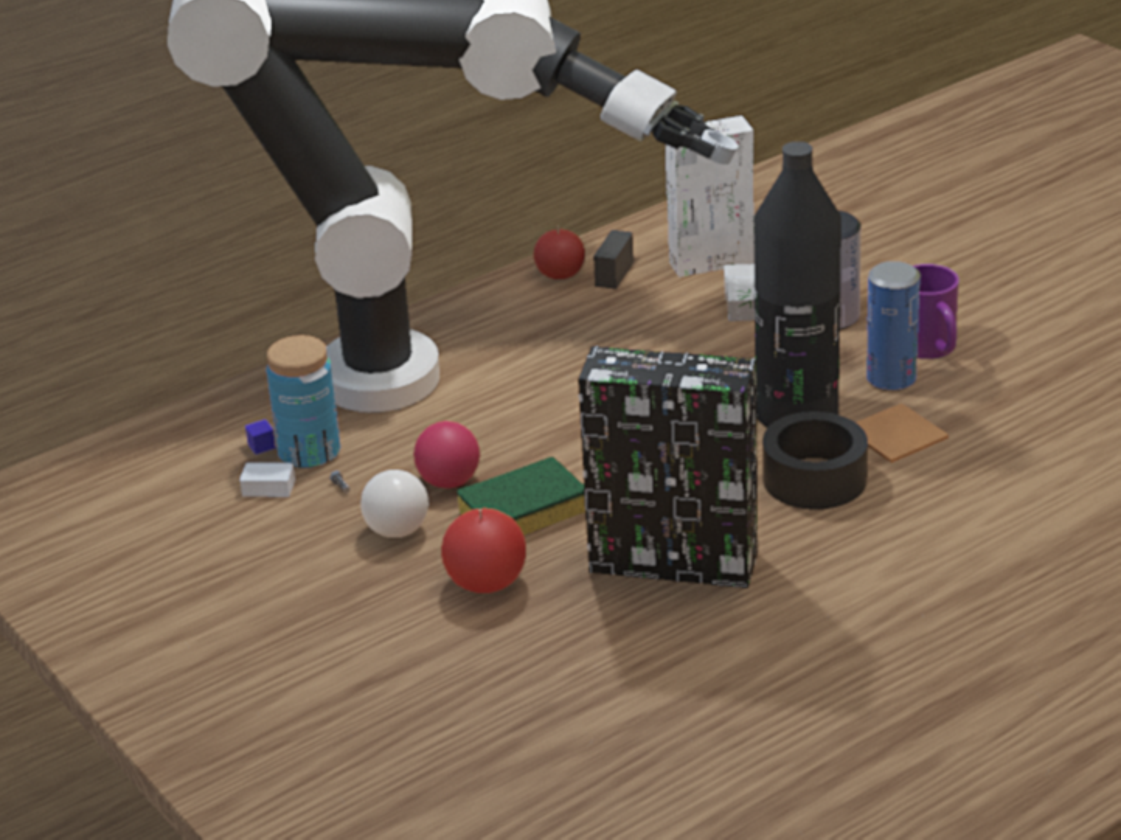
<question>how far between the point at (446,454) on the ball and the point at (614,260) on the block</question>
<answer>1.5 feet.</answer>
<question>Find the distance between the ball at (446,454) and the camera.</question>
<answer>7.8 feet.</answer>
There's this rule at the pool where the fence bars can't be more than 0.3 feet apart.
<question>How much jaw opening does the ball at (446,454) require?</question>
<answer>0.2 feet.</answer>
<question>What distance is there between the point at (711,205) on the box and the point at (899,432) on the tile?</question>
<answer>1.3 feet.</answer>
